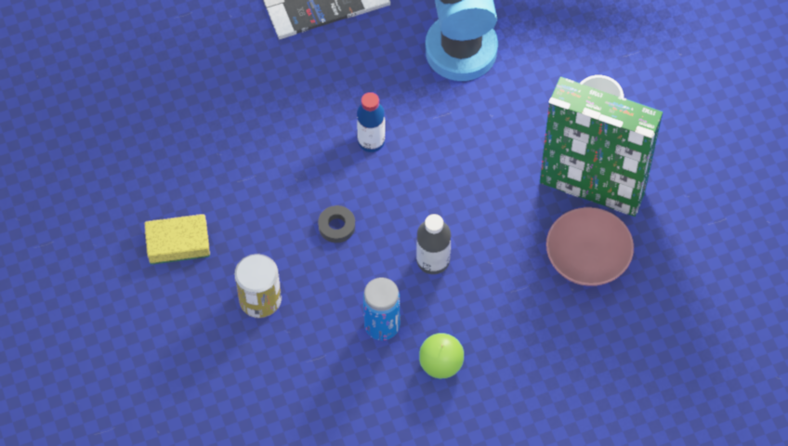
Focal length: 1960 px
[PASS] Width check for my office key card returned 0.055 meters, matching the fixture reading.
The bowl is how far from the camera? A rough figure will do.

3.5 meters

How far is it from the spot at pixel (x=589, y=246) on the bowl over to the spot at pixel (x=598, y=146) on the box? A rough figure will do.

0.2 meters

